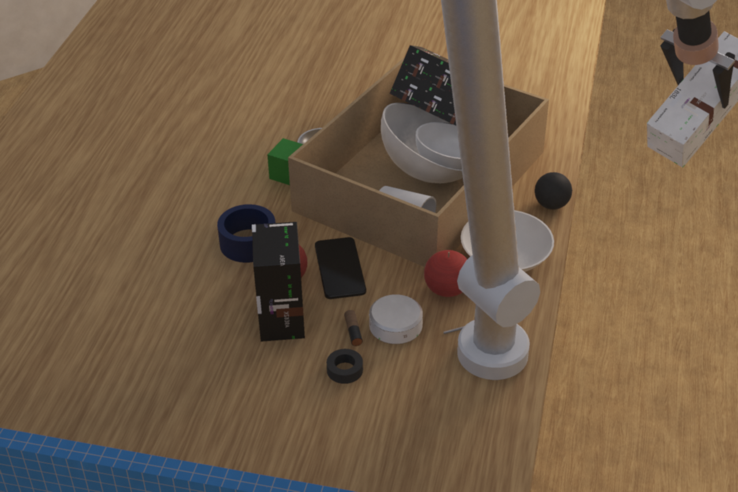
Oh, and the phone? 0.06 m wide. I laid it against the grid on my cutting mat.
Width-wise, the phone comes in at 0.06 m.
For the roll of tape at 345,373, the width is 0.05 m.
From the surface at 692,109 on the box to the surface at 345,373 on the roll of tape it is 0.57 m.
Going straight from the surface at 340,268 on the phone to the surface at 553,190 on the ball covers 0.35 m.
